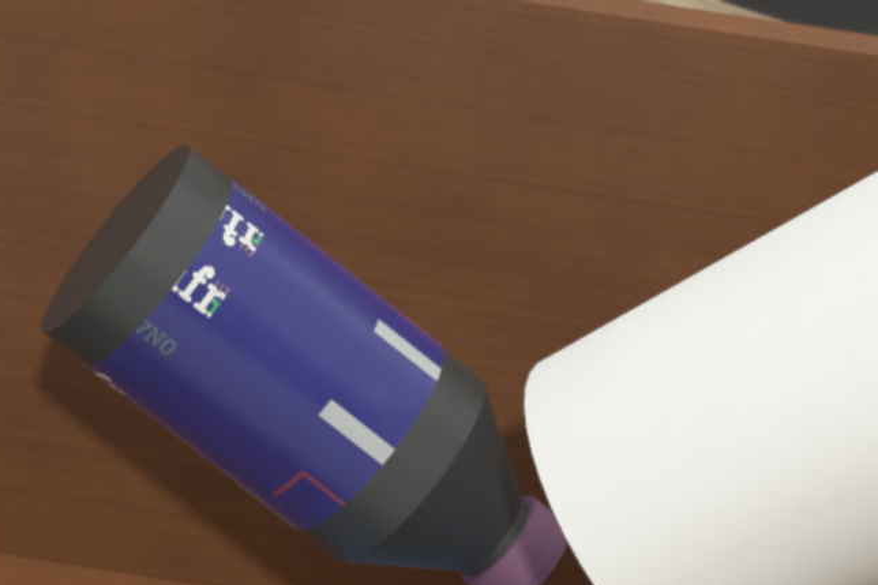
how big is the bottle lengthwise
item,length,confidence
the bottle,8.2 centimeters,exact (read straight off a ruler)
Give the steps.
True size = 8.2 cm (as stated)
Answer: 8.2 cm
